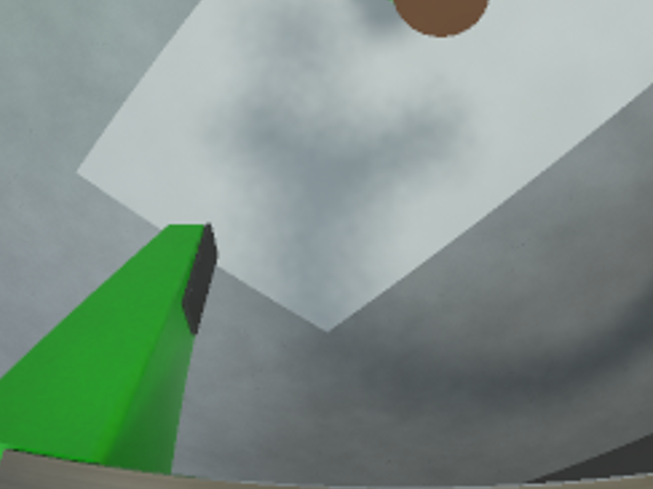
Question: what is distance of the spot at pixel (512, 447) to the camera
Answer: about 65.3 cm

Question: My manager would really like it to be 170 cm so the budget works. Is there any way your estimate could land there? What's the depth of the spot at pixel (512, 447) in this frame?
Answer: about 65.3 cm

